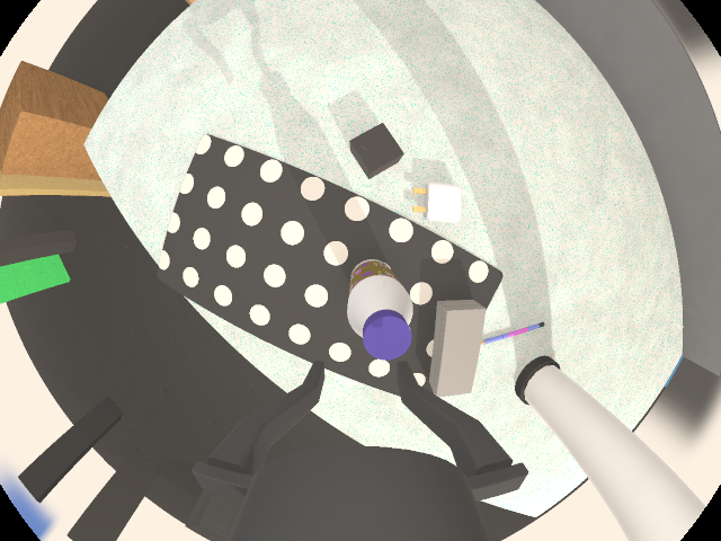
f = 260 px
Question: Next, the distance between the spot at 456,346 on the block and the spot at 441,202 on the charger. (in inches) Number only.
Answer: 6.8

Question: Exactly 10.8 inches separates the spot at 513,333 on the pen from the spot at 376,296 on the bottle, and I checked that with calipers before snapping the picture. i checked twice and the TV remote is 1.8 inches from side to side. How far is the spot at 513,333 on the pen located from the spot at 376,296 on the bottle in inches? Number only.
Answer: 10.8

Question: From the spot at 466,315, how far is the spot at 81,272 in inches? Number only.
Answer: 95.6

